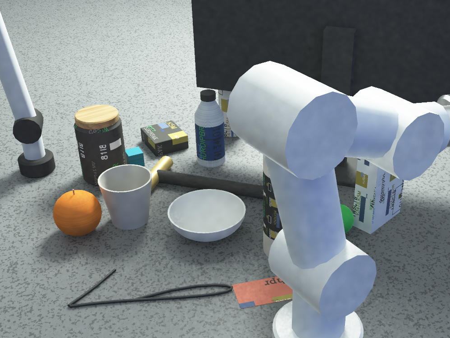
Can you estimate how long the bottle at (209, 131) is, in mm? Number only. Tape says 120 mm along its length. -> 120
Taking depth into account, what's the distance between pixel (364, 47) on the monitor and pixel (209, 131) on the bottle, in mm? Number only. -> 253
